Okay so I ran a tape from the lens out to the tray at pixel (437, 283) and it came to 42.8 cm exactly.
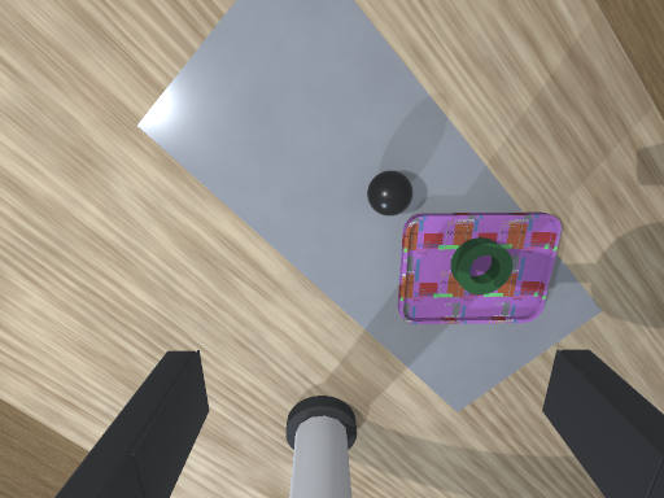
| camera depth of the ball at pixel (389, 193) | 34.3 cm |
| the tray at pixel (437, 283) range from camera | 42.8 cm |
